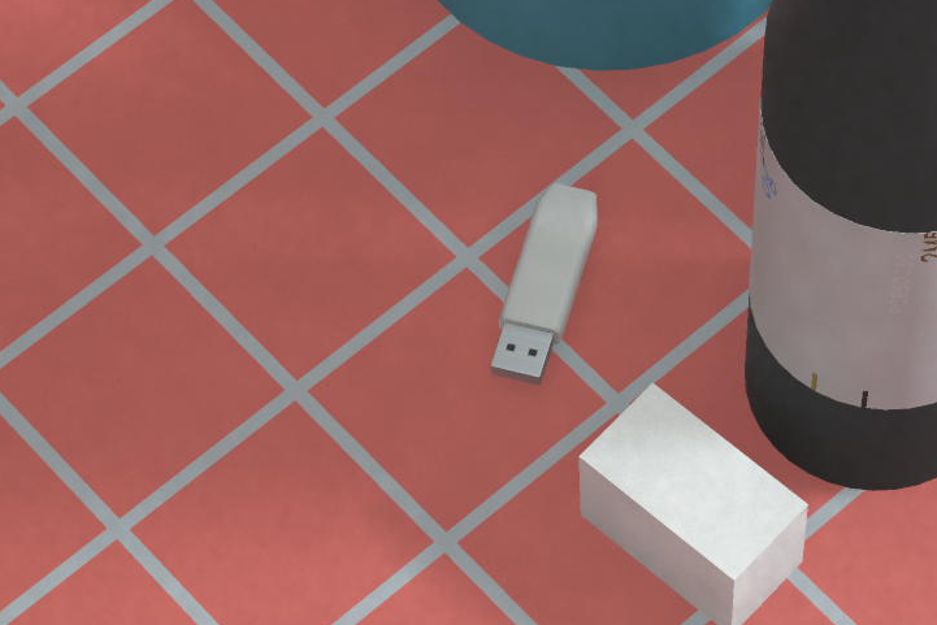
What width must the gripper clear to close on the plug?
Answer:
approximately 1.5cm
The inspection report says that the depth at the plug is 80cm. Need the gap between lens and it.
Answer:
80cm
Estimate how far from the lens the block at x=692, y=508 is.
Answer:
approximately 75cm
